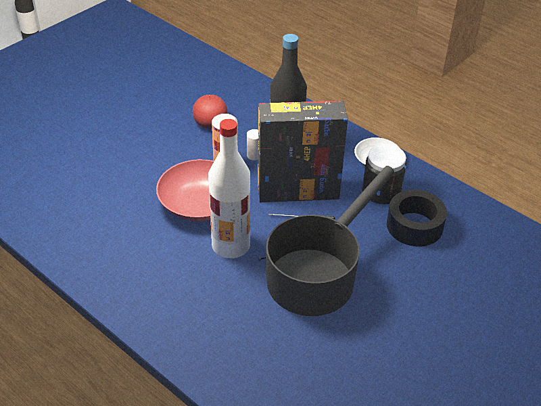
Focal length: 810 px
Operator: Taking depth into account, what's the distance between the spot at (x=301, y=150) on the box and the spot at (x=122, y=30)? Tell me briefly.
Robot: About 80 cm apart.
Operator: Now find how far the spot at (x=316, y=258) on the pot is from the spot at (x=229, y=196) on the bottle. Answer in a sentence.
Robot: They're about 23 cm apart.
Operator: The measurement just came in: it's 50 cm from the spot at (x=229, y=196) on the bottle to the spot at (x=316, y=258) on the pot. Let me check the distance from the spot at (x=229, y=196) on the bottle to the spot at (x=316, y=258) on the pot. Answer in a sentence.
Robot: No need to estimate: it's 50 cm.
